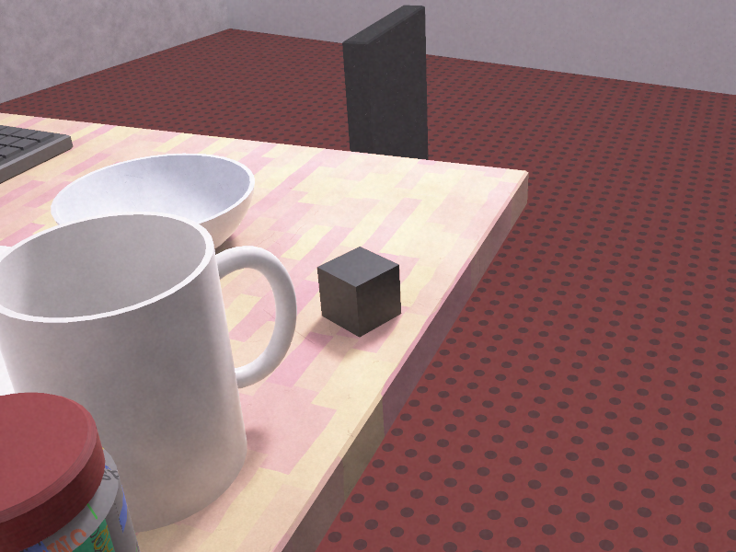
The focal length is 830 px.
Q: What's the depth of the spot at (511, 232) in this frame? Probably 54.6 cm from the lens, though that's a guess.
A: Approximately 234.3 cm.
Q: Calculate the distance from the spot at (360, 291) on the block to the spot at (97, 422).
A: Around 16.9 cm, point to point.
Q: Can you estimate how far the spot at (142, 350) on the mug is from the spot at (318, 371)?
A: approx 14.1 cm
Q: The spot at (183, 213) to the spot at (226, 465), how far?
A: Close to 27.5 cm.
